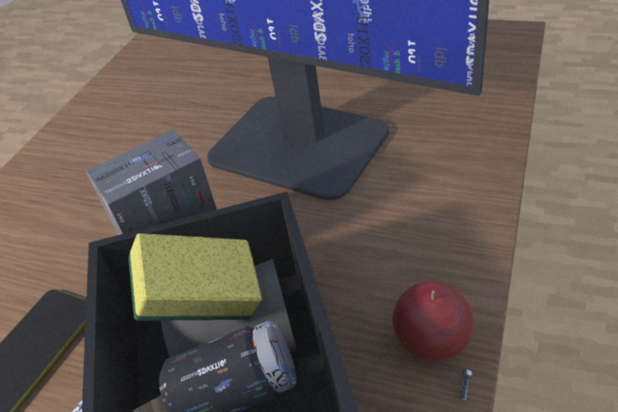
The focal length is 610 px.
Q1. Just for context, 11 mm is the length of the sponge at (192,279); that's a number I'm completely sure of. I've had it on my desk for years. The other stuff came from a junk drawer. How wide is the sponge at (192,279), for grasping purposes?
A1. 7.3 cm

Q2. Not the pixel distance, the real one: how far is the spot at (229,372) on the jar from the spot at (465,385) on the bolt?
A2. 22.7 cm

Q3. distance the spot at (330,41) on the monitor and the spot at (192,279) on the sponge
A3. 33.4 cm

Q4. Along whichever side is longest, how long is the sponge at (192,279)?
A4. Roughly 10.7 cm. The 11 mm figure must have the wrong number or unit.

